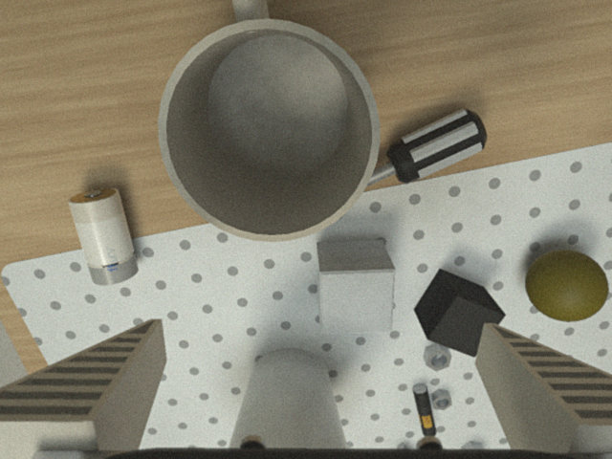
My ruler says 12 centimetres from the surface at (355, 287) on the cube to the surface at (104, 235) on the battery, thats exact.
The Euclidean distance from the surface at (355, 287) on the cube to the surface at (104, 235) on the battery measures 12 centimetres.
